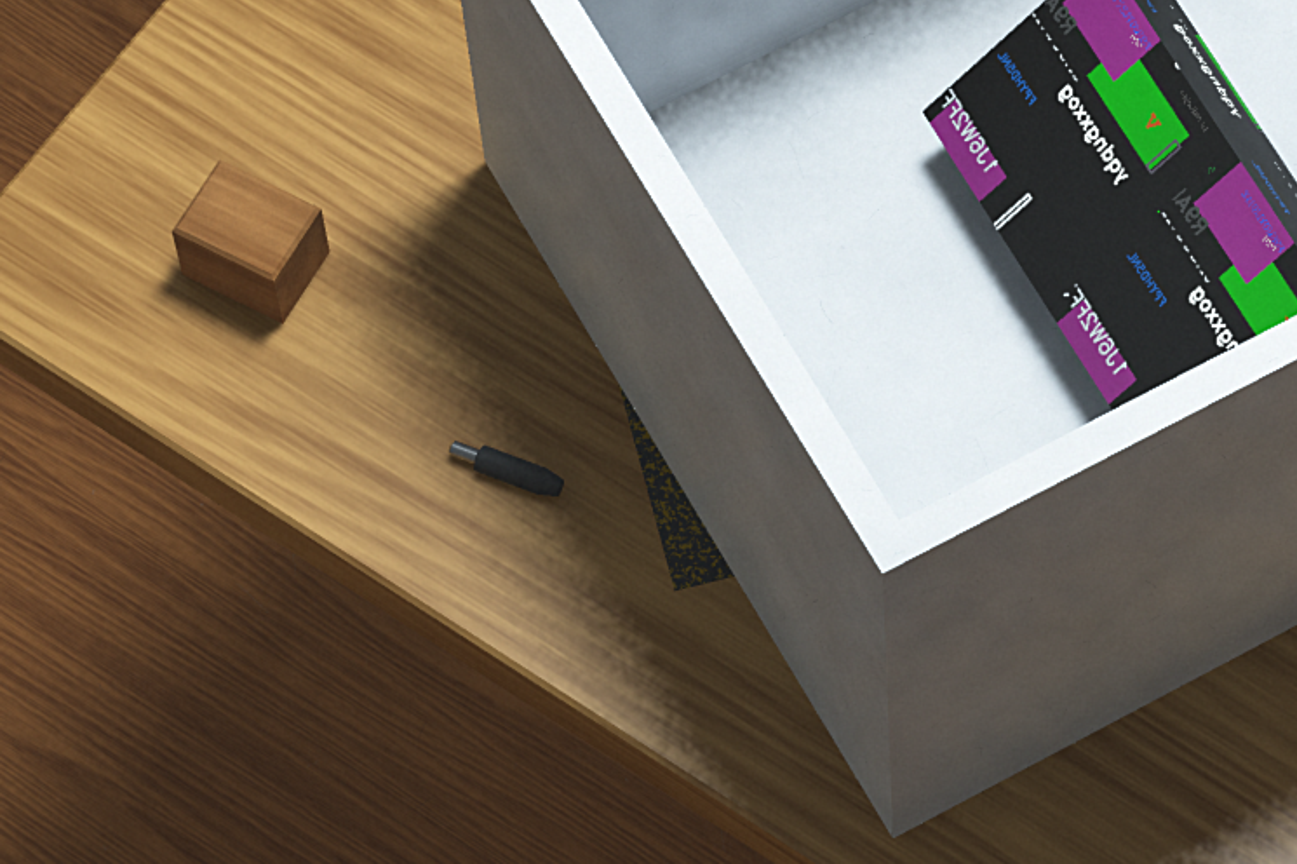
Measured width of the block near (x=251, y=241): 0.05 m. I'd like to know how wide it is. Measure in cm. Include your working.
Real size = 5.0 cm (from the question)
No estimate is needed, so the answer is 5.0 cm.
